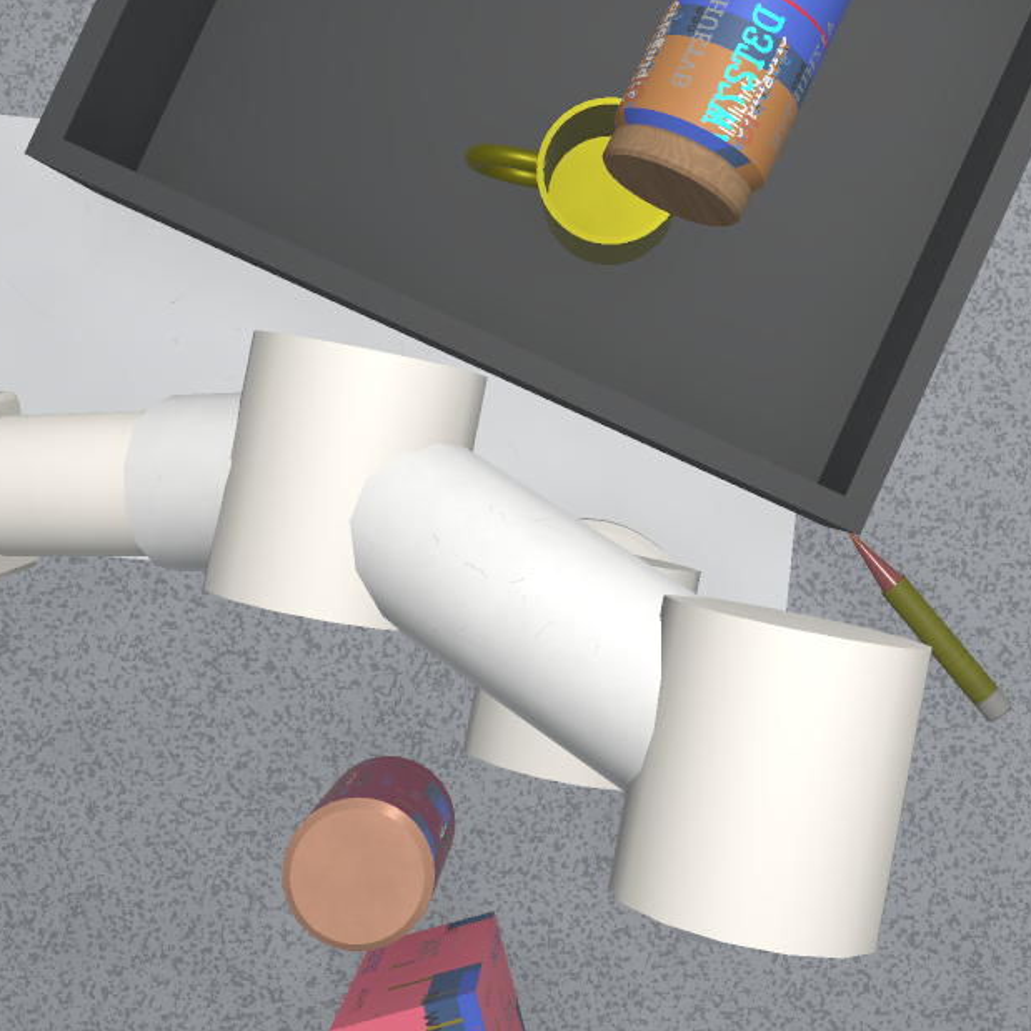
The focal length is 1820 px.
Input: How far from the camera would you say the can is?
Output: ~78.1cm
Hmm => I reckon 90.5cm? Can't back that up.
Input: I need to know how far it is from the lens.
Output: ~78.1cm
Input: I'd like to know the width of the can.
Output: ~6.3cm
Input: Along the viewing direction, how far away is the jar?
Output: ~75.9cm
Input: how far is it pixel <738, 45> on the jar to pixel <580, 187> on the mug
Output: ~16.5cm
